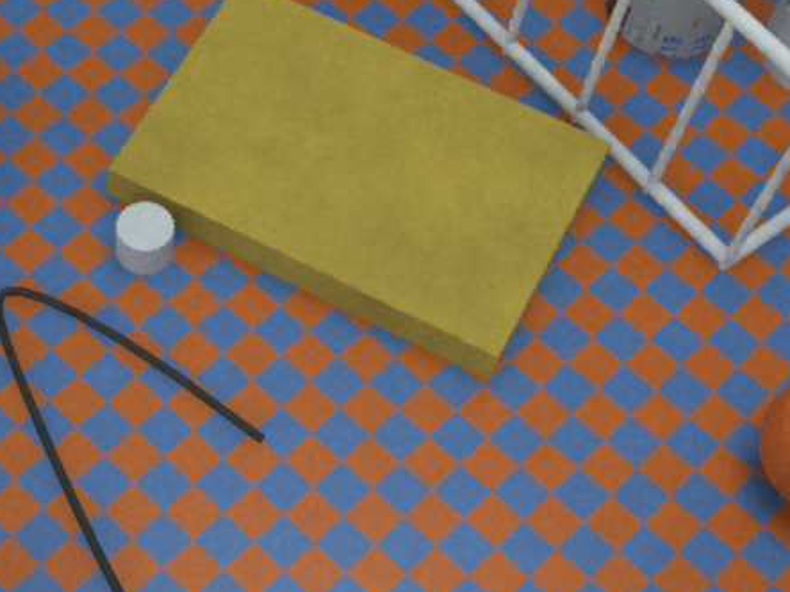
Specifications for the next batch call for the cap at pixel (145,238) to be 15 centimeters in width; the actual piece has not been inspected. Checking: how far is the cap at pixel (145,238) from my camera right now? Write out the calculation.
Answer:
Actual size ≈ 2.6 cm
Edges: (116, 238), (172, 238)
Size in the image = 172 - 116 = 56 px
Focal length ≈ 1710 px
Depth = focal length · actual size / size in the image = 1710 · 2.6 / 56 = 79.4 cm
